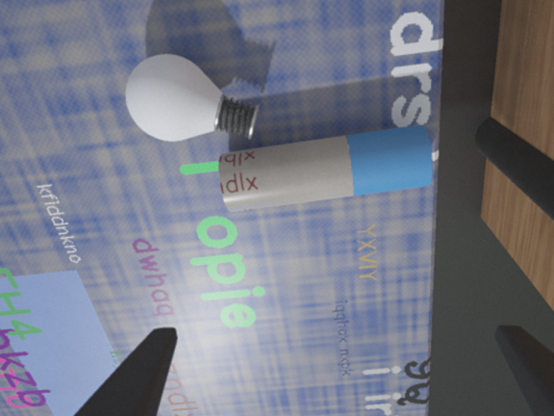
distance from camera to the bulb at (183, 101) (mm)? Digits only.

124

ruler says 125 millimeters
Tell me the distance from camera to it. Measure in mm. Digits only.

125

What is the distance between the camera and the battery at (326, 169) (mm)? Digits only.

137

